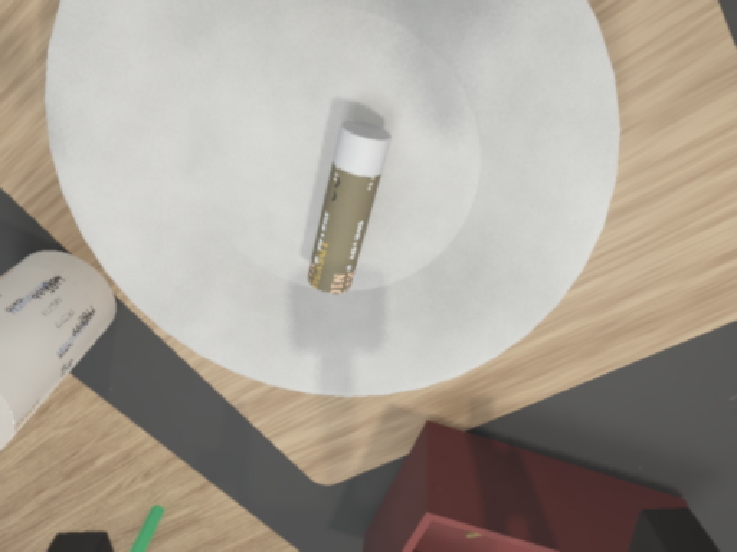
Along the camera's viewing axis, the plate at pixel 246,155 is 8.1 inches out.
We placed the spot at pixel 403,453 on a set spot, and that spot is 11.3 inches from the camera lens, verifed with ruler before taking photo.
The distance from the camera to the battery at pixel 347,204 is 7.6 inches.
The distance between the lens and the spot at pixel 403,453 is 11.3 inches.
